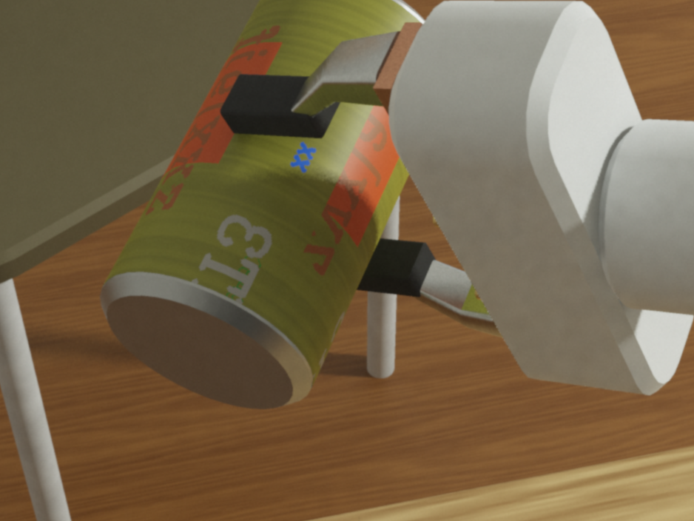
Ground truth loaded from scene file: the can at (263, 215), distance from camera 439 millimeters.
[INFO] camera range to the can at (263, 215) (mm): 439
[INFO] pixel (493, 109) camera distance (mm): 377
